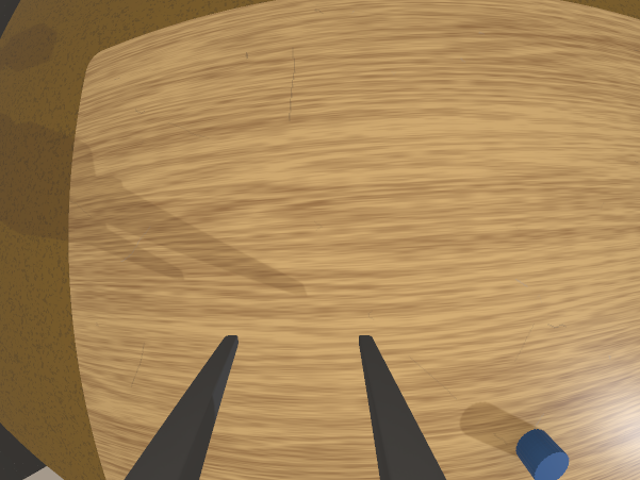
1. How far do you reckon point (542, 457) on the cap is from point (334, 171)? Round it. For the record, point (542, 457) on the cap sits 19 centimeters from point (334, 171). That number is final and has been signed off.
19 centimeters
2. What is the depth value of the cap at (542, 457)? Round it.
13 centimeters
